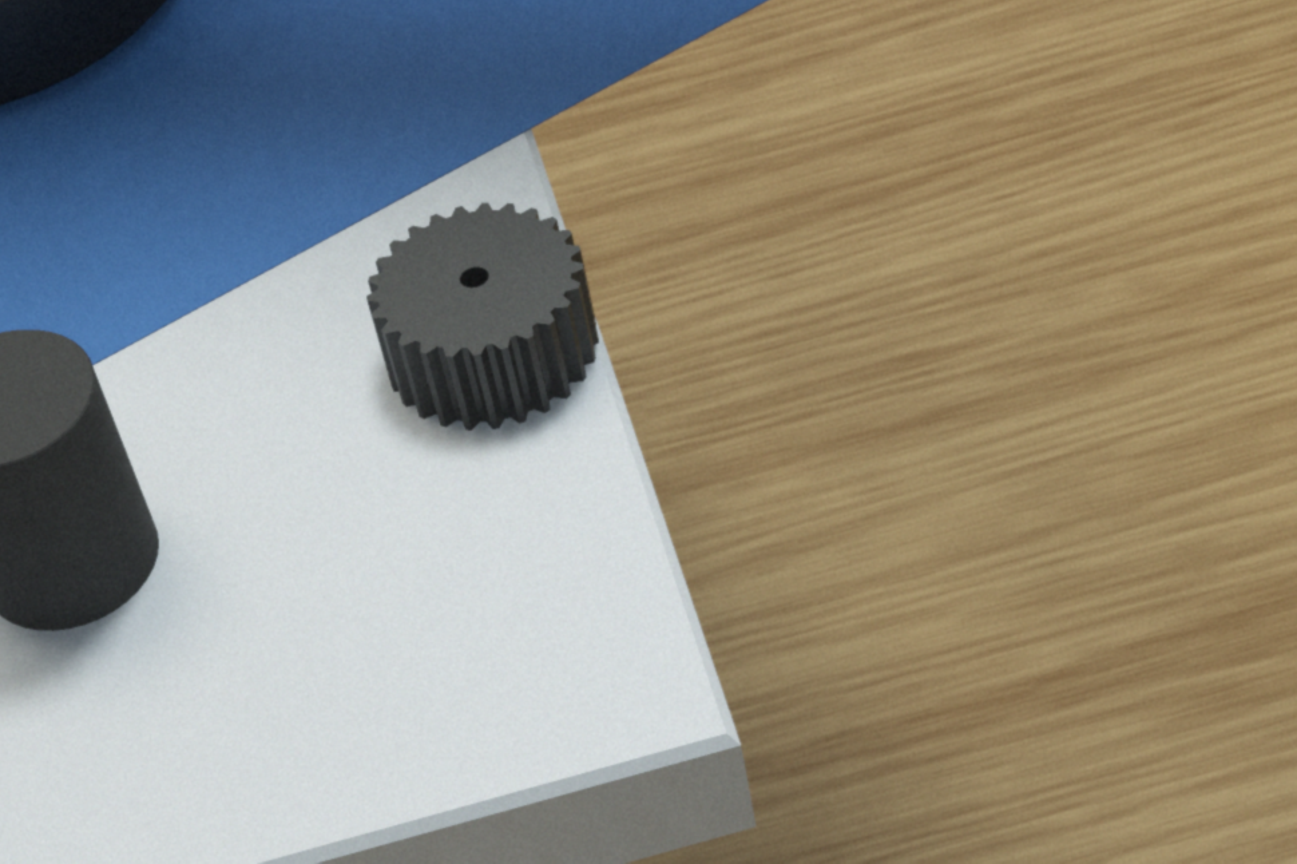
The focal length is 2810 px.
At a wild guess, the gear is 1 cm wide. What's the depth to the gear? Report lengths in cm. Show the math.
Physical span ≈ 4.4 cm
Edges: (379, 341), (588, 291)
Apparent span = sqrt((588 - 379)^2 + (341 - 291)^2) = 215 px
Distance from the camera = focal length * physical span / apparent span = 2810 * 4.4 / 215 = 57.5 cm
